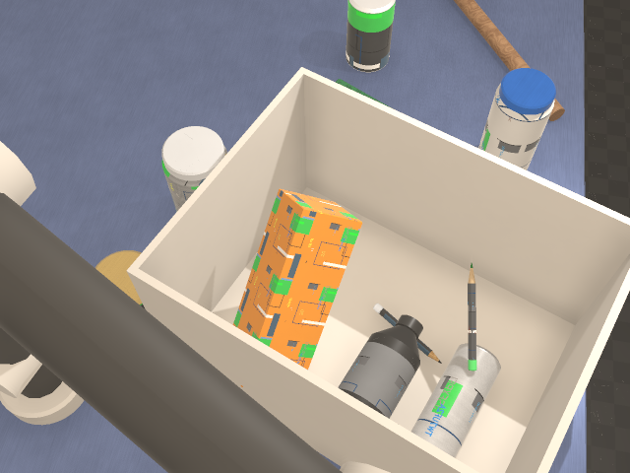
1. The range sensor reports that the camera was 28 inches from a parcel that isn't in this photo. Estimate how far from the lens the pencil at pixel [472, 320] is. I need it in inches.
roughly 30 inches
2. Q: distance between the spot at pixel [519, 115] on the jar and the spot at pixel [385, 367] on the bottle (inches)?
roughly 14 inches
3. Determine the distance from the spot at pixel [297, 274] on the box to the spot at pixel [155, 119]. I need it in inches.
roughly 17 inches
